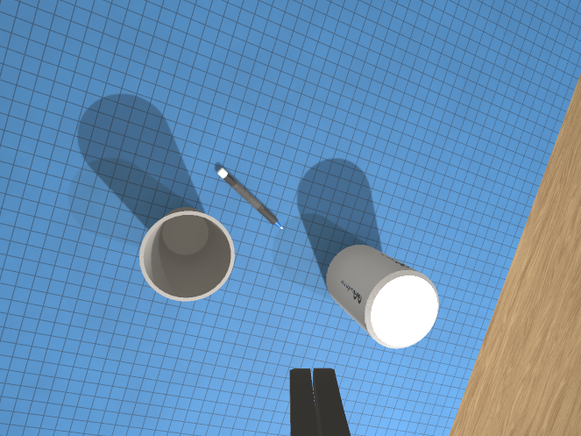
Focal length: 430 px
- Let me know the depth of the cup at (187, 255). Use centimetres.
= 43.2
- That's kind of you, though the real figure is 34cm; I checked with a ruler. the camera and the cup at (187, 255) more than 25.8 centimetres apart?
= Yes.
